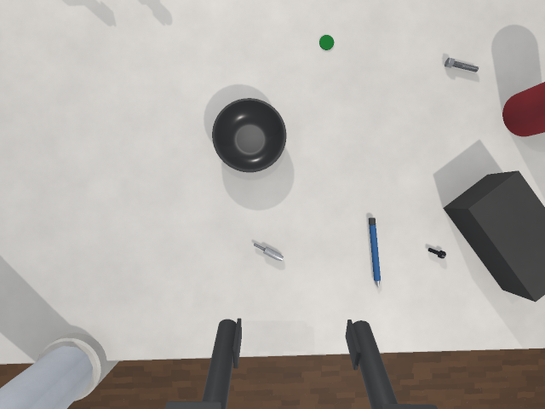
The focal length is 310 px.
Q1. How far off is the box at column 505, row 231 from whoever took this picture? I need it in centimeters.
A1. 40.6 centimetres

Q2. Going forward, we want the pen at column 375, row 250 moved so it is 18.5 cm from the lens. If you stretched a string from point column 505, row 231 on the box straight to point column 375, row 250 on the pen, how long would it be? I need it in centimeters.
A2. 16.8 centimetres

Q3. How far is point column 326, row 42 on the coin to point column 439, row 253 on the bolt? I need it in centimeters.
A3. 35.6 centimetres

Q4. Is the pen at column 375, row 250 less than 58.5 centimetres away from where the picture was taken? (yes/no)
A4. yes

